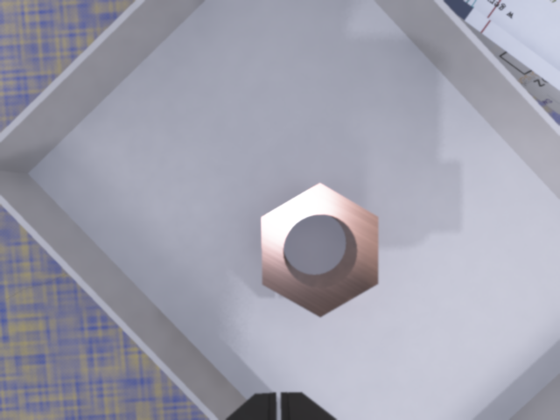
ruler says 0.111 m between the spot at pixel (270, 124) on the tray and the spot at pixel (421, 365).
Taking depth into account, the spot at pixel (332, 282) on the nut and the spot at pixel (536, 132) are 0.086 m apart.
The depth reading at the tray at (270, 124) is 0.135 m.
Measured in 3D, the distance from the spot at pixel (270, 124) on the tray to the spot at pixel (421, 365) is 0.111 m.
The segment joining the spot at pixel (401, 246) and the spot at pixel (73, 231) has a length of 0.124 m.
